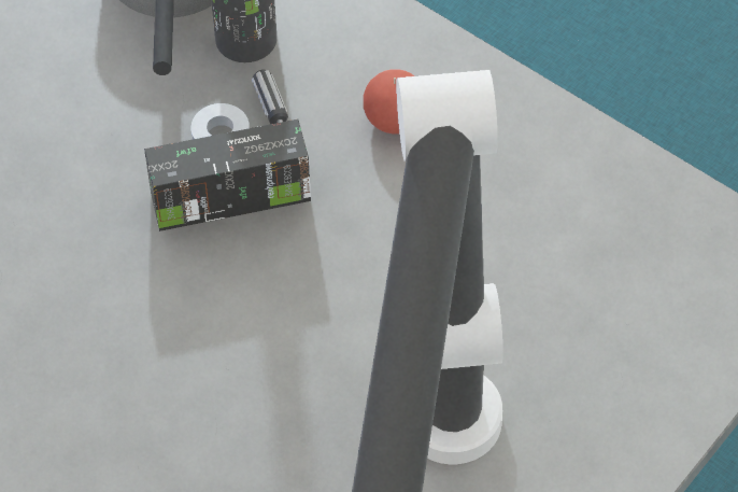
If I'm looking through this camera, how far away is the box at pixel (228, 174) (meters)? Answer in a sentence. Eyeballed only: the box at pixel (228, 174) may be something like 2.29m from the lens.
The box at pixel (228, 174) is at a depth of 2.91m.

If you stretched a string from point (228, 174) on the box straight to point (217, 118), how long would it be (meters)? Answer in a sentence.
As the crow flies, point (228, 174) on the box to point (217, 118) is 0.15m.

